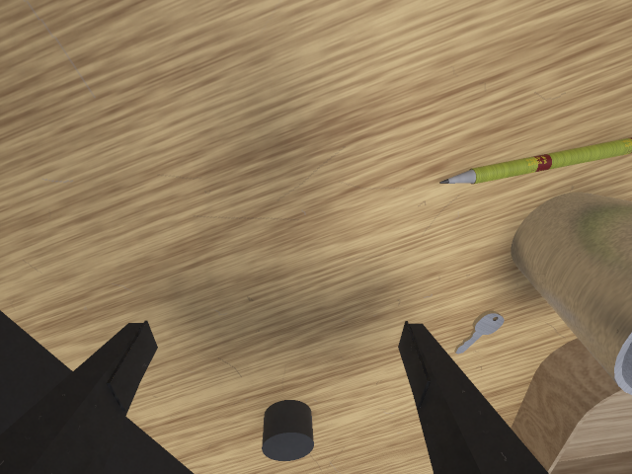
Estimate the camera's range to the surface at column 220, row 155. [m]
Around 0.143 meters

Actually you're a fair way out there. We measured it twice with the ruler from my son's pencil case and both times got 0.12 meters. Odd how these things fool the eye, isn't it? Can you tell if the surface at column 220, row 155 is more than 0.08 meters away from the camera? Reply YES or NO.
YES

